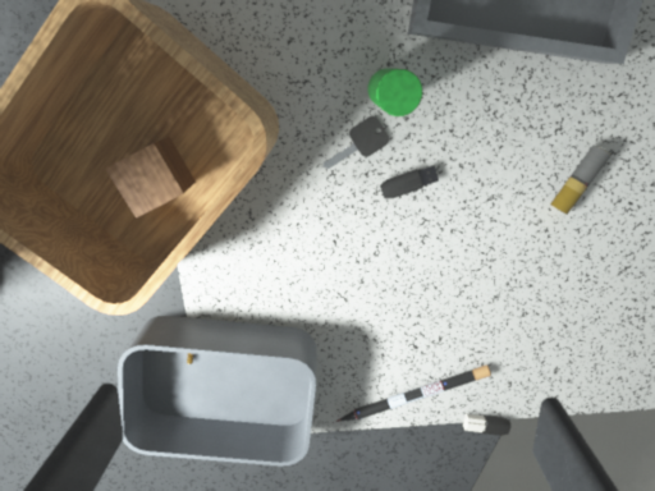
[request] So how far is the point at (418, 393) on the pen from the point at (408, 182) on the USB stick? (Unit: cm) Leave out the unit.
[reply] 17.6
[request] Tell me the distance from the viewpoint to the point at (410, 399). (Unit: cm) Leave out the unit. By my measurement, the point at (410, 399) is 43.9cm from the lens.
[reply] 43.9
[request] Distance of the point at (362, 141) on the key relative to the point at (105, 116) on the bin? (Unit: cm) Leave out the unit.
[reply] 18
